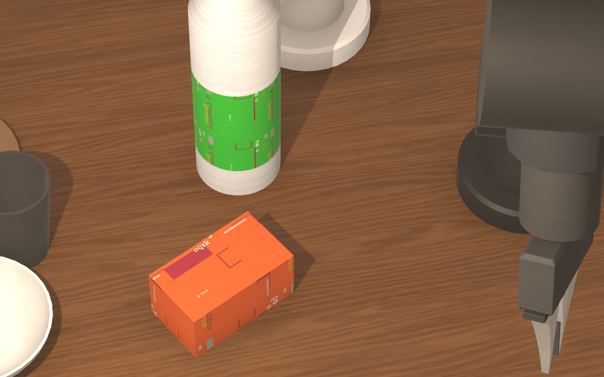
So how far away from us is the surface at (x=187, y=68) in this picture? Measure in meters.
The z-distance from the camera to the surface at (x=187, y=68) is 1.99 m.
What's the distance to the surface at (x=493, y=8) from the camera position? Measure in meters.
The surface at (x=493, y=8) sits 1.21 m from the camera.
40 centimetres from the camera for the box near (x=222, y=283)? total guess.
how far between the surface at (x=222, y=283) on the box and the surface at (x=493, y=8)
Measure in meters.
From the surface at (x=222, y=283) on the box to the surface at (x=493, y=8) it is 0.6 m.
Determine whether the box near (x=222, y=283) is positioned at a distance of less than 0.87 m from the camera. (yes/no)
No
